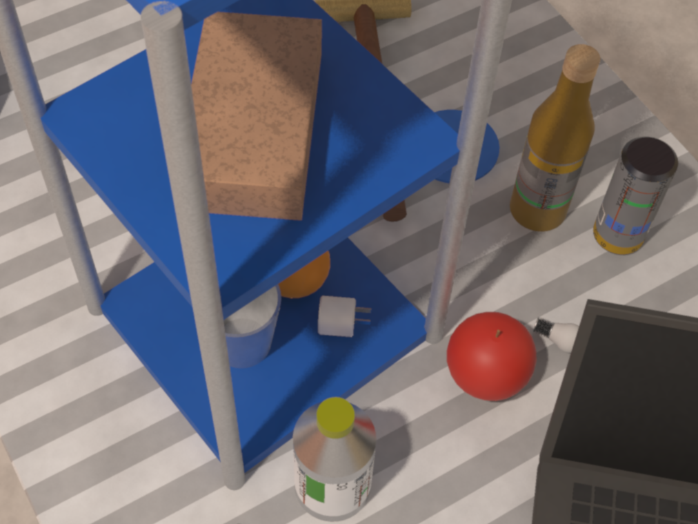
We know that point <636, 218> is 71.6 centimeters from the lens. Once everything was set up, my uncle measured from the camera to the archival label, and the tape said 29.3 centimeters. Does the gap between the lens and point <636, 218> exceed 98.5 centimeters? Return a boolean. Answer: False
